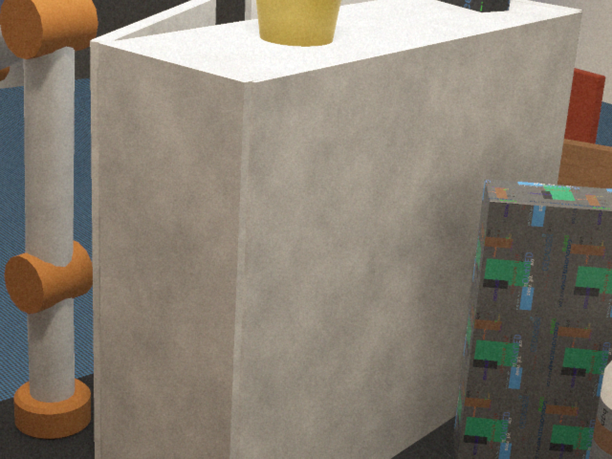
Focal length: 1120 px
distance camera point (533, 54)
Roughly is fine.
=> 1.11 metres
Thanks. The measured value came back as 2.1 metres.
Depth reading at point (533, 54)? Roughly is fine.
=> 2.1 metres
